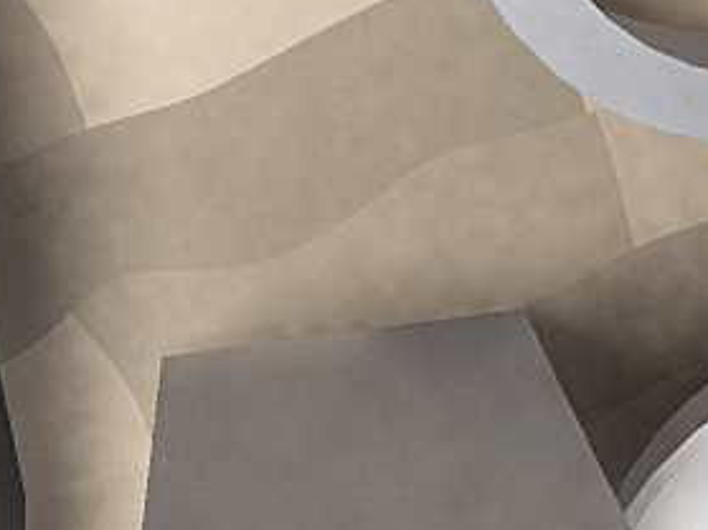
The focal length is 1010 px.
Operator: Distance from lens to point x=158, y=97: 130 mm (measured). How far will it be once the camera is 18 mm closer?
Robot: 112 mm
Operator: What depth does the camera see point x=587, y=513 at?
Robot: 110 mm
